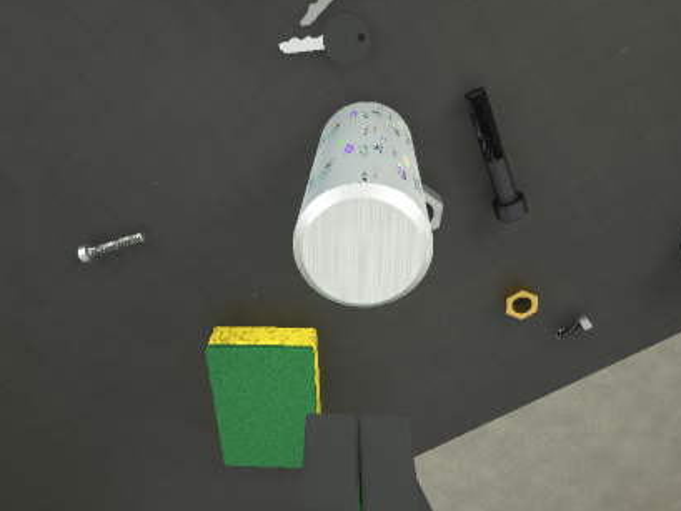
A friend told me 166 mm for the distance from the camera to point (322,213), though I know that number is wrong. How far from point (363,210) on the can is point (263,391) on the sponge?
Approx. 224 mm.
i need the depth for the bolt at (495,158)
Approx. 311 mm.
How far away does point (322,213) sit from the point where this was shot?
Approx. 200 mm.
